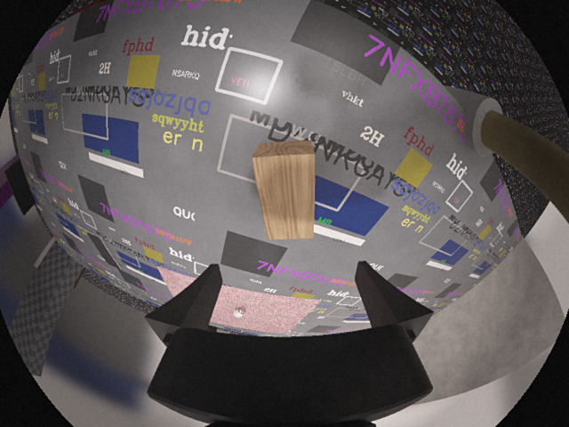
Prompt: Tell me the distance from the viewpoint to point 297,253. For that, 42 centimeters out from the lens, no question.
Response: 42 centimeters

